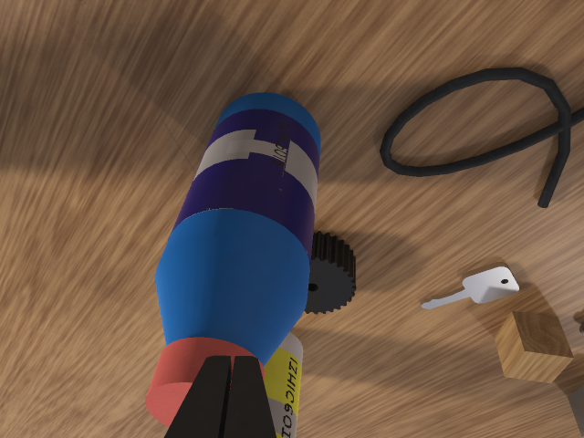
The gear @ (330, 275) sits 251 mm from the camera.
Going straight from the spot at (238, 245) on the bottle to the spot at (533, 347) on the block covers 211 mm.
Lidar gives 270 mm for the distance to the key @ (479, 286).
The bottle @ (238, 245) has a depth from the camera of 138 mm.
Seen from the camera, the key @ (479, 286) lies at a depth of 270 mm.
